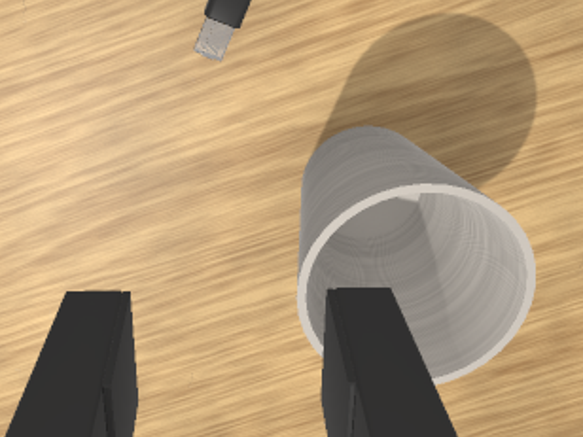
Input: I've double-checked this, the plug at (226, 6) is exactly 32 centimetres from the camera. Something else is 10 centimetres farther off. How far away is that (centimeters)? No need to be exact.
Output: That would be 42 centimetres.
